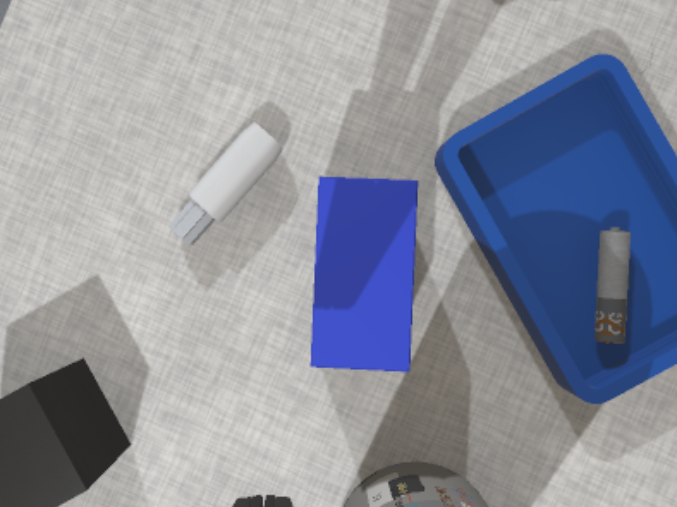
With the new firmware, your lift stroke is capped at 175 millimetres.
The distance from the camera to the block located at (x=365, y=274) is 177 millimetres.
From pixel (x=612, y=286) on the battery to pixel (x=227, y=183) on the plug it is 156 millimetres.
